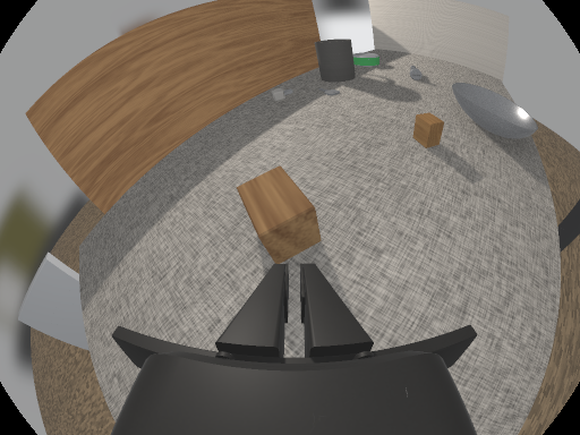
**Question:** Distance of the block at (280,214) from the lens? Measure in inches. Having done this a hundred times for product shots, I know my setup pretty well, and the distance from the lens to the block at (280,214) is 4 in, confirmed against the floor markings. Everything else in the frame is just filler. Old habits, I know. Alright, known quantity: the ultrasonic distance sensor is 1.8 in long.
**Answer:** 4 in

